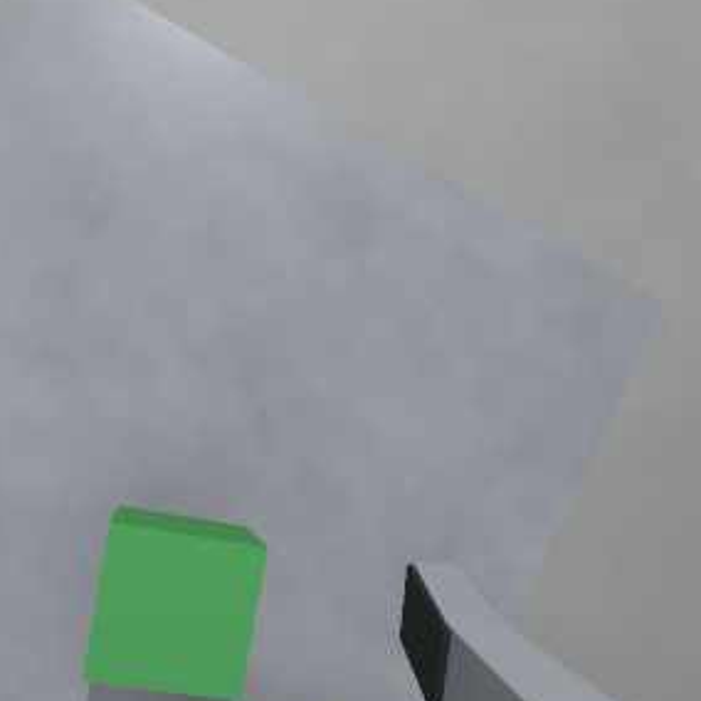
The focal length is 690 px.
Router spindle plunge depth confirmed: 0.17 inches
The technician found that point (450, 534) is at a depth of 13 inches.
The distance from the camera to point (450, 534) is 13 inches.
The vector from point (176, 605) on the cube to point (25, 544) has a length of 3.5 inches.
